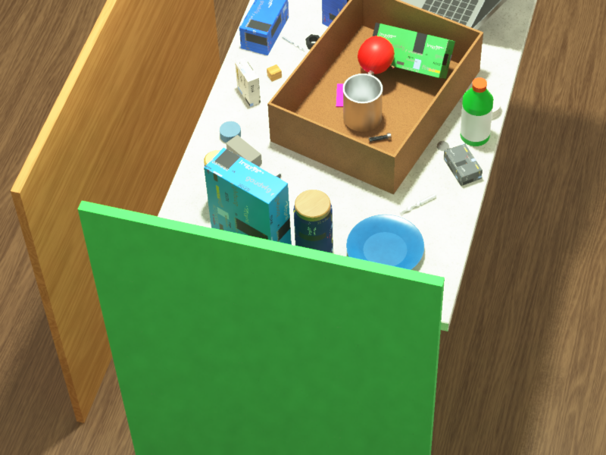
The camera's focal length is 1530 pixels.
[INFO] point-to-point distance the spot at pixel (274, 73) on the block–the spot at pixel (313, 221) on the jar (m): 0.52
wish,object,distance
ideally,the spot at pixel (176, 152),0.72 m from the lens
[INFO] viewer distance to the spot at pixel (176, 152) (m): 4.03
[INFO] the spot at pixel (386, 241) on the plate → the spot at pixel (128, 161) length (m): 0.83
